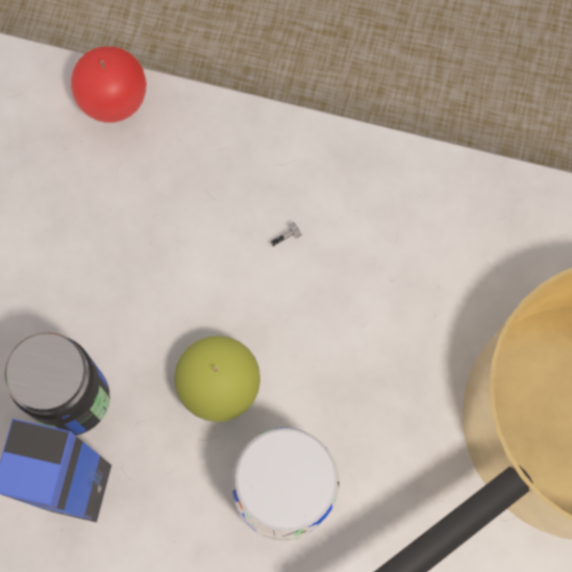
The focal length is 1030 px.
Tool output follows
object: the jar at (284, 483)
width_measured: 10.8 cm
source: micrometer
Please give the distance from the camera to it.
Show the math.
Physical span = 10.8 cm (as stated)
Edges: (245, 522), (323, 443)
Span in pixels = √((323 − 245)² + (522 − 443)²) = 111 px
Distance from the camera = focal length × physical span ÷ span in pixels = 1030 × 10.8 ÷ 111 = 100.2 cm
